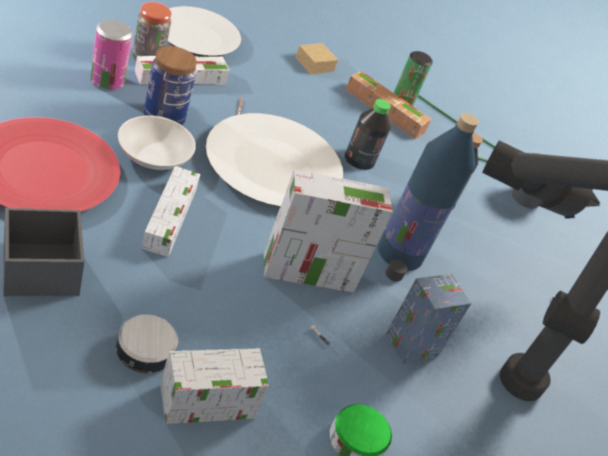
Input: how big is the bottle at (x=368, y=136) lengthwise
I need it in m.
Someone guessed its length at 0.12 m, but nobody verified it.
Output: around 0.15 m
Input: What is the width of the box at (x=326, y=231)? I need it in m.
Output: around 0.17 m
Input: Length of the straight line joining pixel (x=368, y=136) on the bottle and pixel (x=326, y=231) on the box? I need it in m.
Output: around 0.36 m
